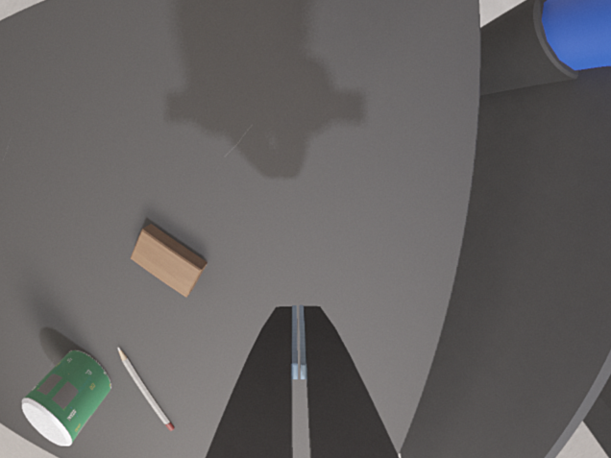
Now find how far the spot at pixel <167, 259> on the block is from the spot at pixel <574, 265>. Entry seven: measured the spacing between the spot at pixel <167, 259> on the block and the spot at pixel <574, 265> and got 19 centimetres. 19 centimetres.
